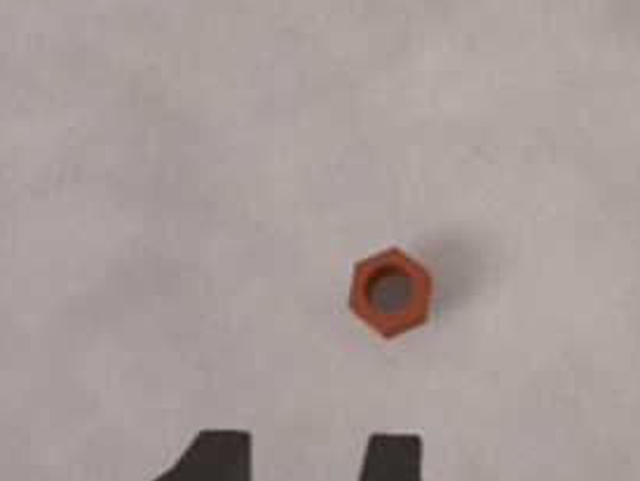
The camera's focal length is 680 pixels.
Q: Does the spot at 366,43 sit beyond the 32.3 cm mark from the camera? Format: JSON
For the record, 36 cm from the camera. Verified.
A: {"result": true}
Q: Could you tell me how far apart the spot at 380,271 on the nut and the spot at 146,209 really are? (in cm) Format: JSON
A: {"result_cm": 12.4}
